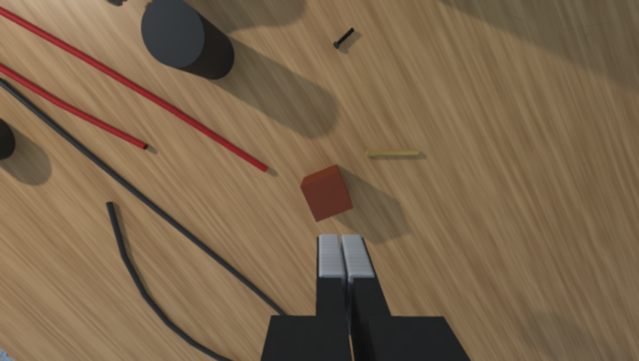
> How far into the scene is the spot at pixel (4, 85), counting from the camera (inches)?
7.1in
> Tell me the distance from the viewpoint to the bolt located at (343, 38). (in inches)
6.6in
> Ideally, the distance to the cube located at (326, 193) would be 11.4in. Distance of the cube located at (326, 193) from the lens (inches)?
6.6in
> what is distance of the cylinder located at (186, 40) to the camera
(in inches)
5.2in
